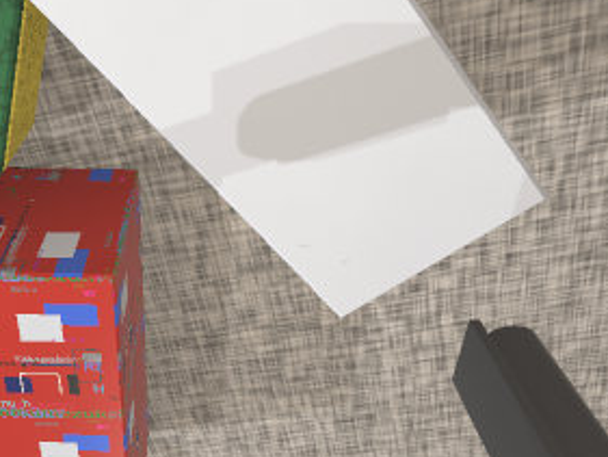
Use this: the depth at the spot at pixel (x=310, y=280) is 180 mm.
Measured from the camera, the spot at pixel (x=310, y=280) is 180 mm away.
